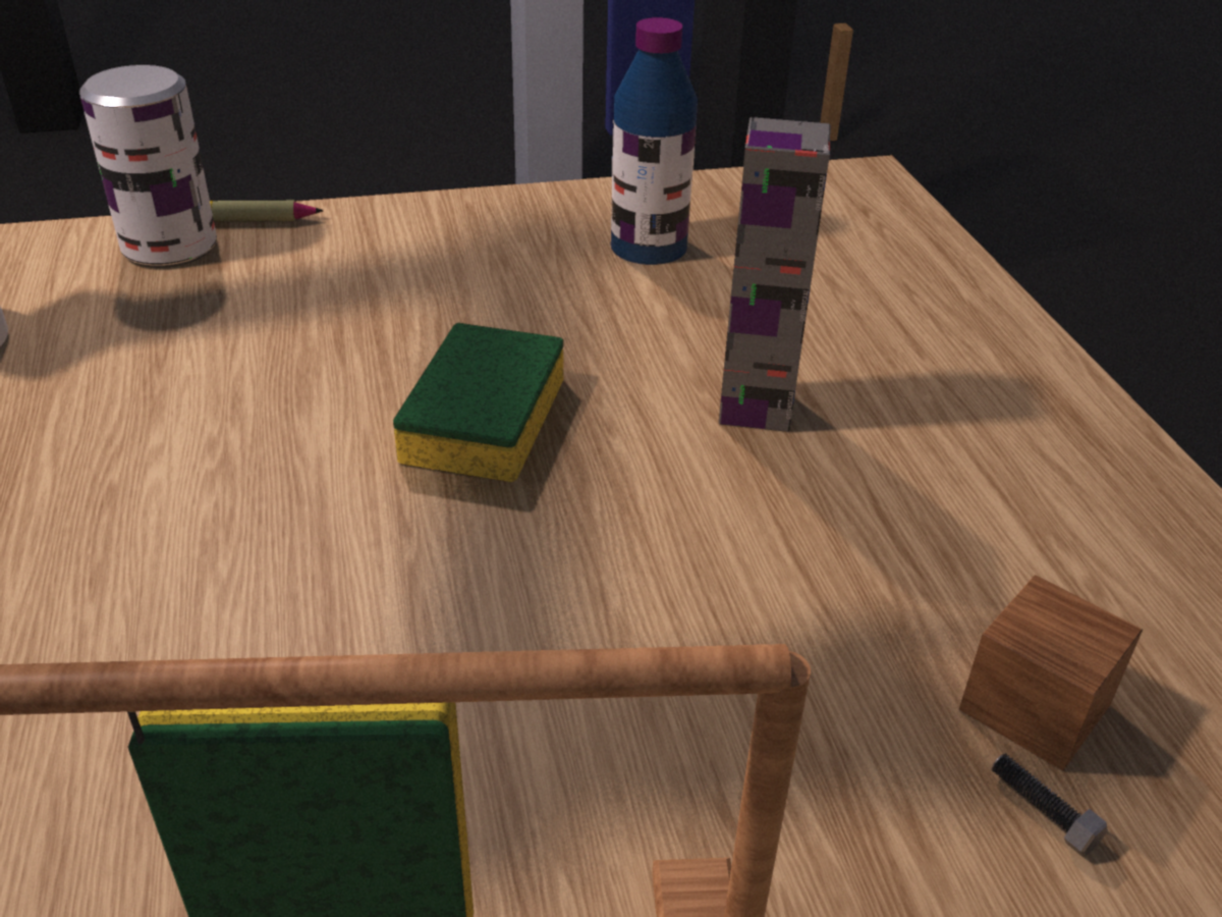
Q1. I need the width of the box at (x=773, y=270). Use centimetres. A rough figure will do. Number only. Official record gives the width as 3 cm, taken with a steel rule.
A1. 3

